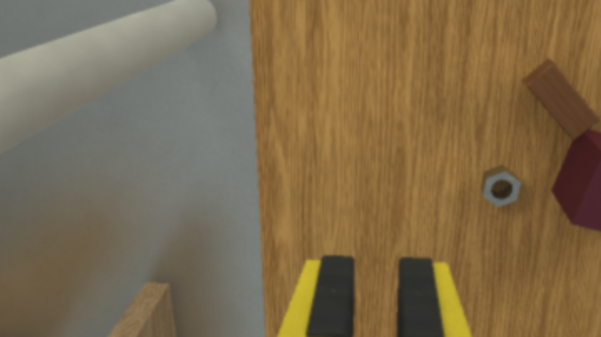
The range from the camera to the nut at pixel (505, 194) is 416 mm.
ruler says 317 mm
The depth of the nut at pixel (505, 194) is 317 mm.
